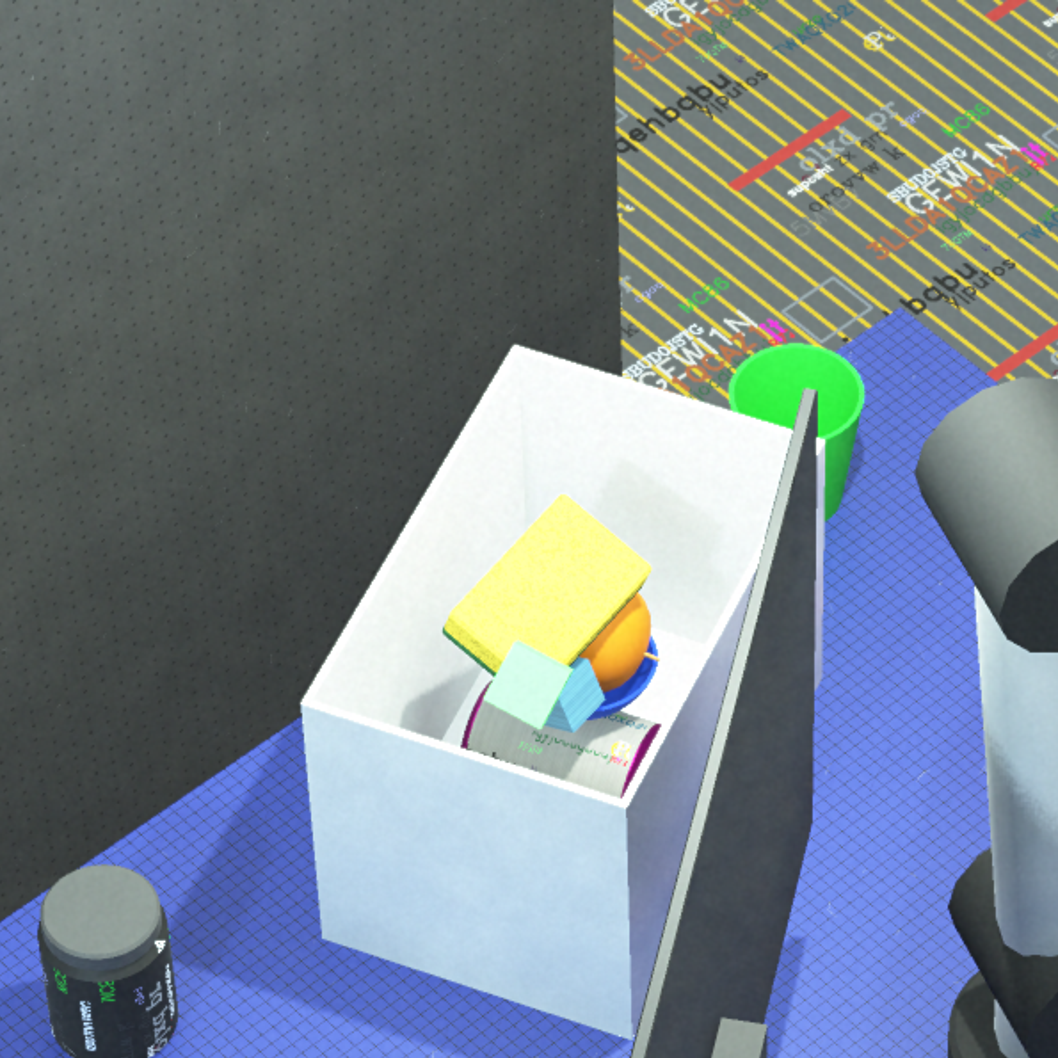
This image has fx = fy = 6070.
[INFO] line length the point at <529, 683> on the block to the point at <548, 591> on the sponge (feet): 0.3
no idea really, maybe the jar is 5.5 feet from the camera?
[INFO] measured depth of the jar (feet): 11.4
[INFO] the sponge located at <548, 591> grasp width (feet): 0.2
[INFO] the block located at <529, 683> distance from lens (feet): 11.5
